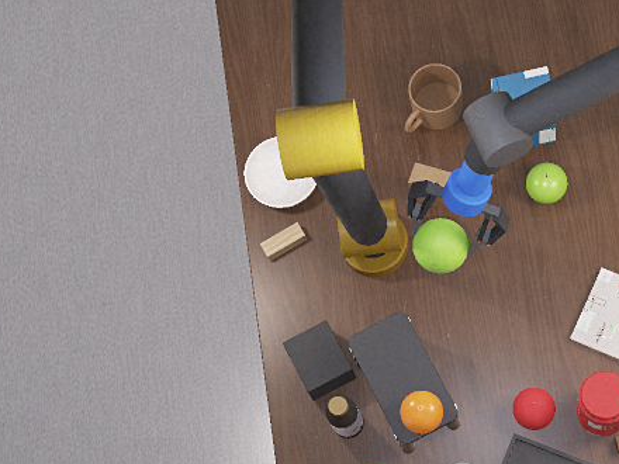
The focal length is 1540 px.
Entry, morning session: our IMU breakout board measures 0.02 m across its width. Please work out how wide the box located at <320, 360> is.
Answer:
0.08 m.
